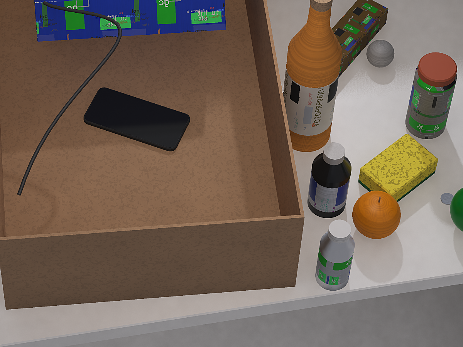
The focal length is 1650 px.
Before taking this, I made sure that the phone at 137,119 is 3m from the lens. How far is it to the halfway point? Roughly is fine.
1.5m
